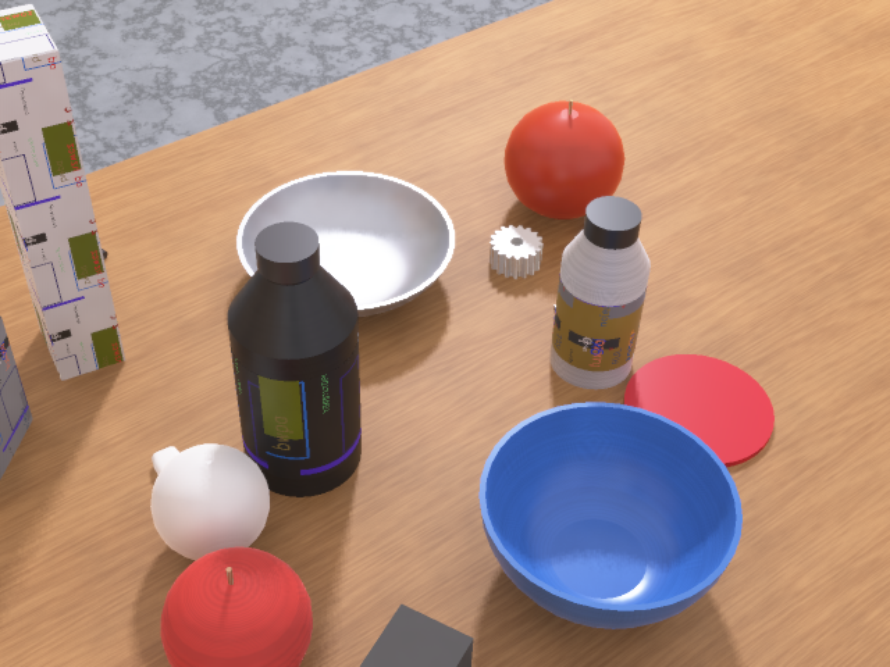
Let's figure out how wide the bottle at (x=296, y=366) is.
6.1 centimetres
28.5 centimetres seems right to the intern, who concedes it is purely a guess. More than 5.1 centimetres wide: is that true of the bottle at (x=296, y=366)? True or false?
true
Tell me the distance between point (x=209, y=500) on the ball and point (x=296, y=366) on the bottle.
7.7 centimetres
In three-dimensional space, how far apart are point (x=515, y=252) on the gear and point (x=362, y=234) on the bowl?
10.4 centimetres
